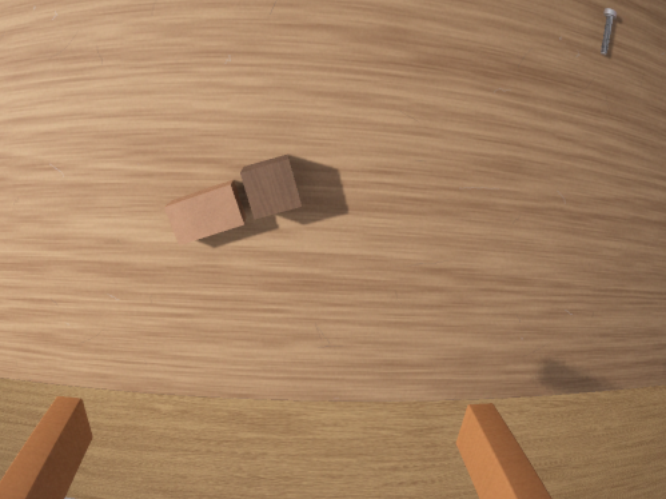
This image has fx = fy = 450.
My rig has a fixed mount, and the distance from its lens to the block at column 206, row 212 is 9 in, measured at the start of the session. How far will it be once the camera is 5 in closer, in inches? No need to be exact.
Going by the figure you gave, it's 4 in.
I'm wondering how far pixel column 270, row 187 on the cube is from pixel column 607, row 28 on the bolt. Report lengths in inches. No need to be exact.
I get 9 in.
